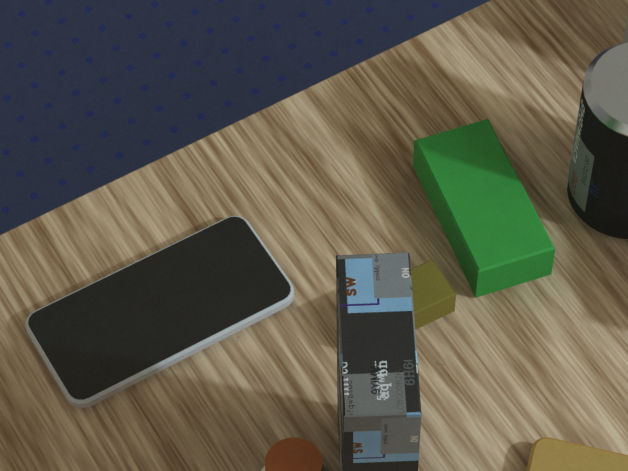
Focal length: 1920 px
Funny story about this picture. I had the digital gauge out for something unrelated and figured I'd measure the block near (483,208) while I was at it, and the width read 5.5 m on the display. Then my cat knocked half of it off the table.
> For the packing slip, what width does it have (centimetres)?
I think there's been a mix-up: it looks like 5.5 centimetres, not 5.5 m.
